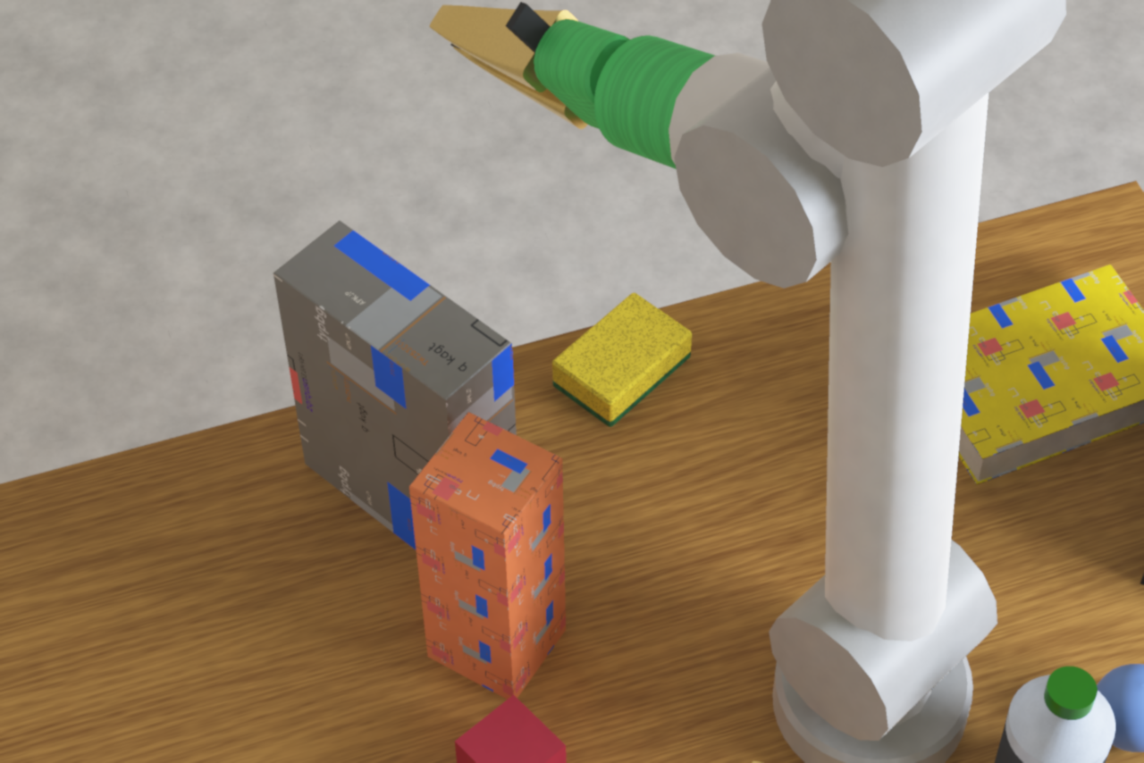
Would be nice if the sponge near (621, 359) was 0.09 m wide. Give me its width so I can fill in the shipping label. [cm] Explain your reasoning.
Depth ≈ 174.3 cm
Edges: (592, 326), (651, 391)
Span in pixels = √((651 − 592)² + (391 − 326)²) = 88 px
Focal length ≈ 2420 px
Real span = depth × span in pixels / focal length = 174.3 × 88 / 2420 = 6.3 cm
